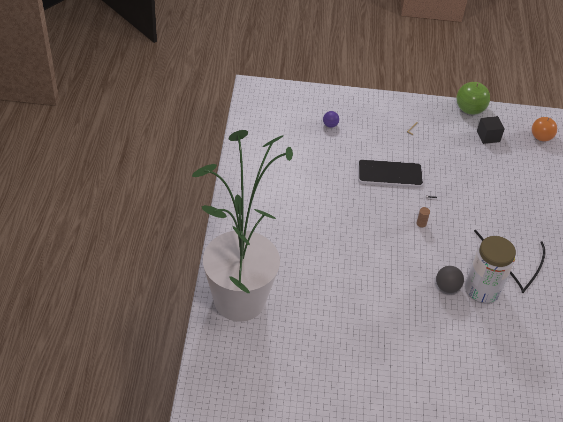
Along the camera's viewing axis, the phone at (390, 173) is 7 feet out.
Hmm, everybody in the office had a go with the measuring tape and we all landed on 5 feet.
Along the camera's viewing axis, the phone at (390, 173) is 5 feet out.
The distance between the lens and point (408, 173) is 5 feet.
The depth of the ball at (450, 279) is 4 feet.
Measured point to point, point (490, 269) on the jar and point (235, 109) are 2 feet apart.
